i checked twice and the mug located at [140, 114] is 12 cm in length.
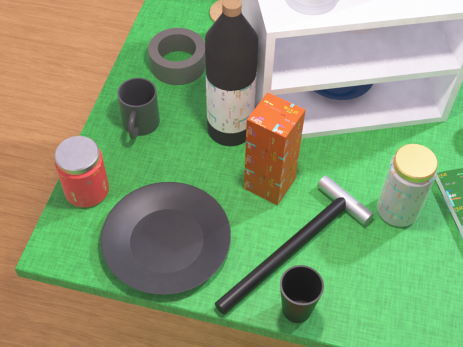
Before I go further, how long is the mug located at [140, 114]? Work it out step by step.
True size = 12.0 cm (your figure)
Answer: 12.0 cm
